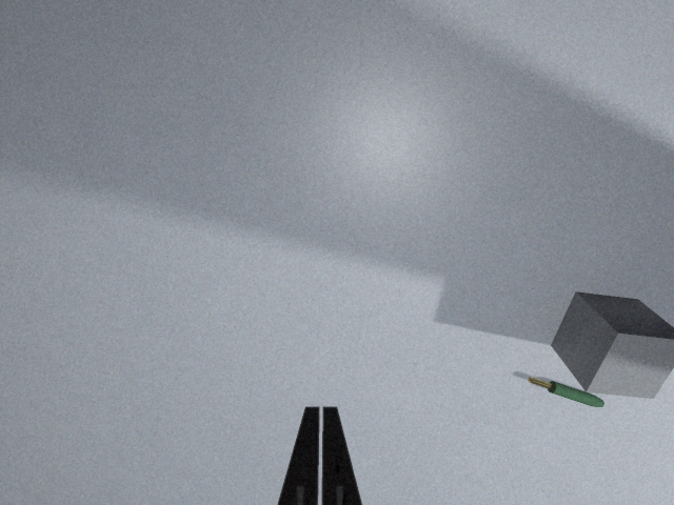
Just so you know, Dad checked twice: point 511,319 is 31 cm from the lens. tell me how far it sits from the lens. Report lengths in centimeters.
31 cm.
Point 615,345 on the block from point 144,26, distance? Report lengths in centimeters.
32.9 cm.
